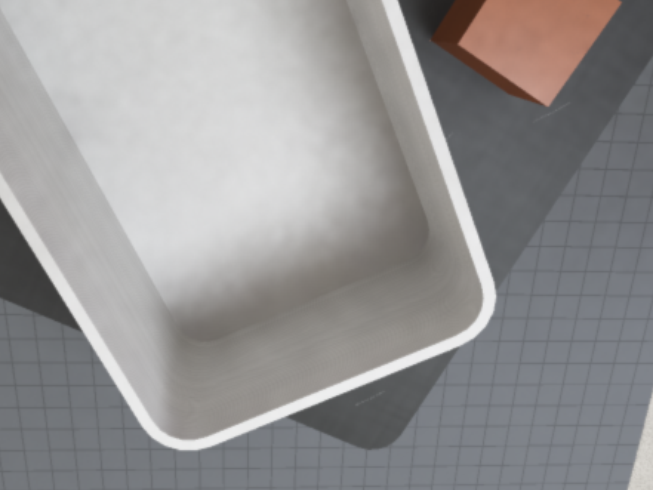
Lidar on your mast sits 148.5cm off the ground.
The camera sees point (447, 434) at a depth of 34.8cm.
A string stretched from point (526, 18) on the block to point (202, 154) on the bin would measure 13.6cm.
